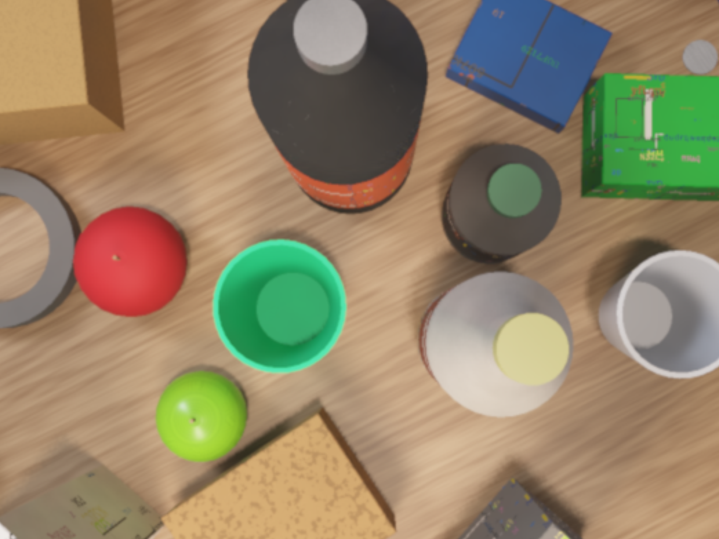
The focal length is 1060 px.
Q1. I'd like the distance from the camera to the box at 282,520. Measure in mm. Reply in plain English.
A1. The box at 282,520 sits about 677 millimeters away.

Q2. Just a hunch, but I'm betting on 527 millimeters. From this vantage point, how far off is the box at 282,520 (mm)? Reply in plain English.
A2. The depth is 677 millimeters.

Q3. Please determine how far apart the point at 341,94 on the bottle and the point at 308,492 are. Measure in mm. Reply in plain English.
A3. Close to 303 millimeters.

